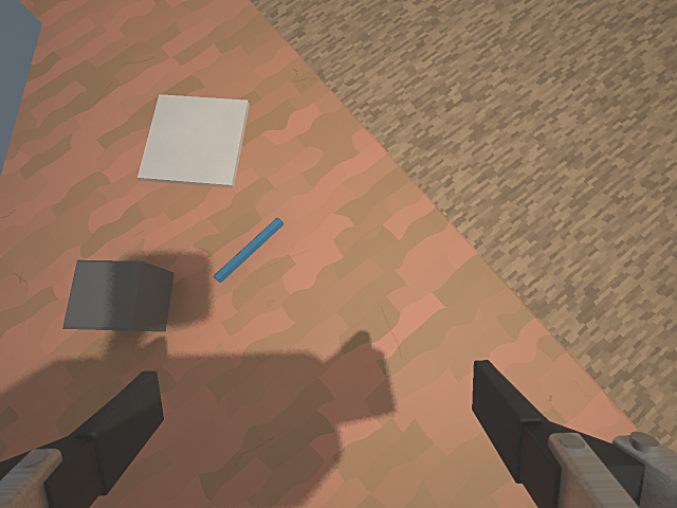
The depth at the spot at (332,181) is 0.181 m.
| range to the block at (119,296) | 0.141 m |
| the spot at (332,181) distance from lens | 0.181 m |
